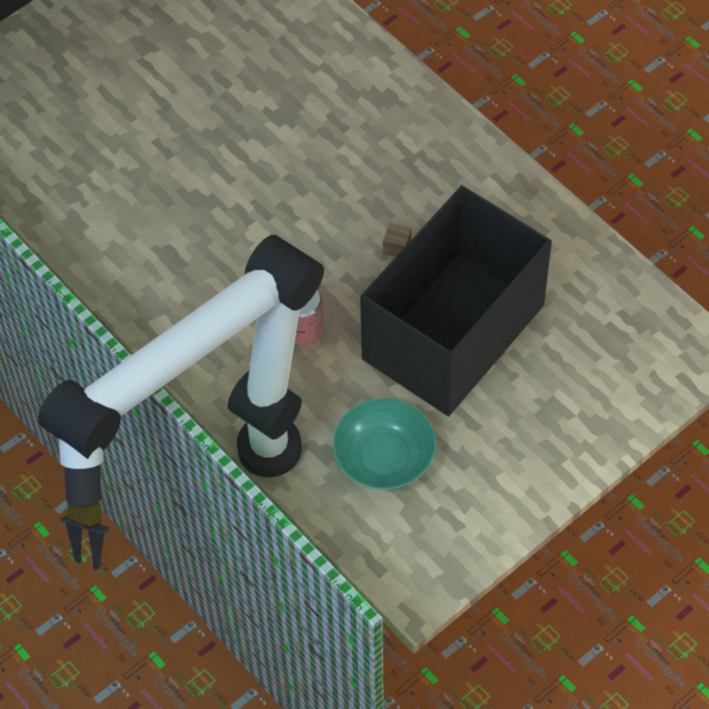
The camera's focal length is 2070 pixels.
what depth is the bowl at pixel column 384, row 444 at Roughly 3.72 m.
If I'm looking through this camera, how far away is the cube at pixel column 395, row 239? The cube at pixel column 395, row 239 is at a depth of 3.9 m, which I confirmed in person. That's 3.9 m.
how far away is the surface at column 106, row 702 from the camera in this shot That's 4.19 m.
